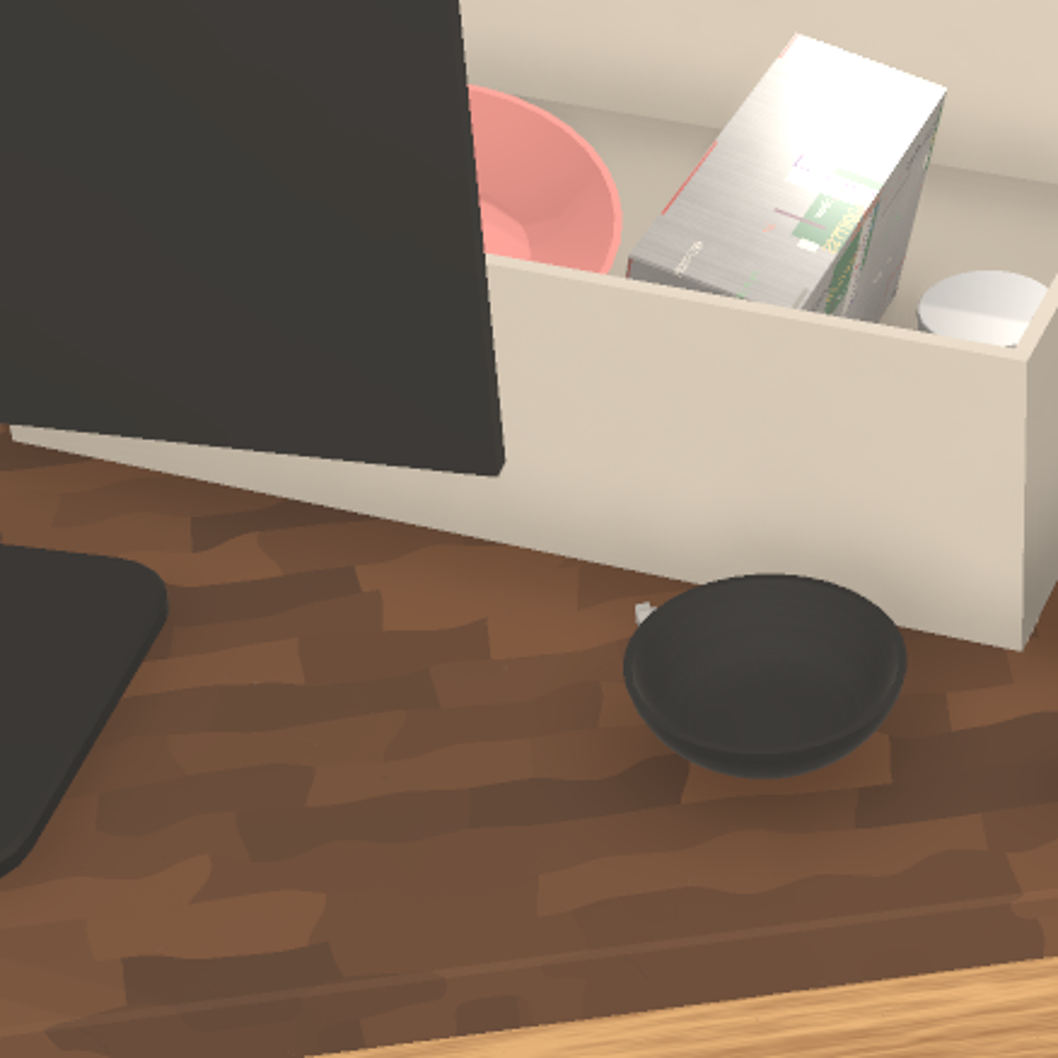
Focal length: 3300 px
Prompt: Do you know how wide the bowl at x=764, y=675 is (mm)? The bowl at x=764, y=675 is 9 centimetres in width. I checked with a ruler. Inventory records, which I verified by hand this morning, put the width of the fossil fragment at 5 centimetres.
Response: 90

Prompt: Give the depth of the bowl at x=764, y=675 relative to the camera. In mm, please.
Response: 1104

